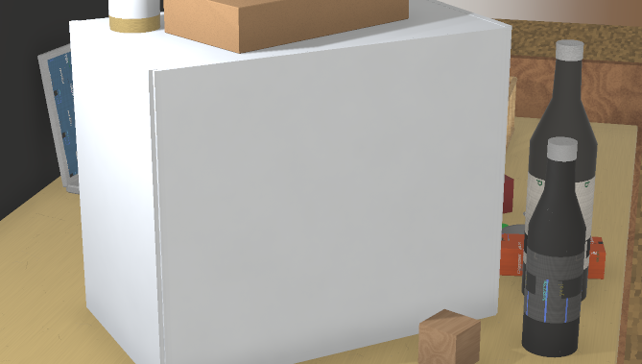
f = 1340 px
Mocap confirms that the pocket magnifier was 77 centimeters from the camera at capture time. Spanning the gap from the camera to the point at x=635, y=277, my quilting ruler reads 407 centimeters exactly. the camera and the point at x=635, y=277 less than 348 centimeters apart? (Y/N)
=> N
